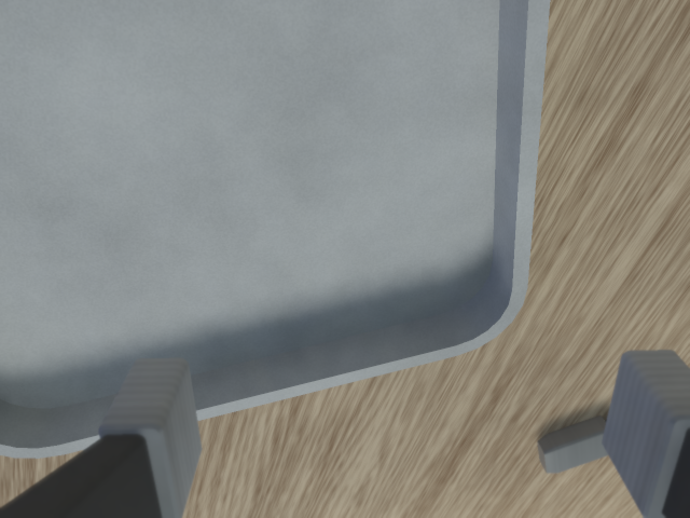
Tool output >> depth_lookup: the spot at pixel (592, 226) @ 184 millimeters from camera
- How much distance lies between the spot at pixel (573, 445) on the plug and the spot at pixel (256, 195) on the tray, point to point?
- Around 177 millimeters
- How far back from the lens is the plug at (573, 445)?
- Around 245 millimeters
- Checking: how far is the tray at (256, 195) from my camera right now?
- Around 151 millimeters
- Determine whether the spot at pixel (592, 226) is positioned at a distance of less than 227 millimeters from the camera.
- Yes
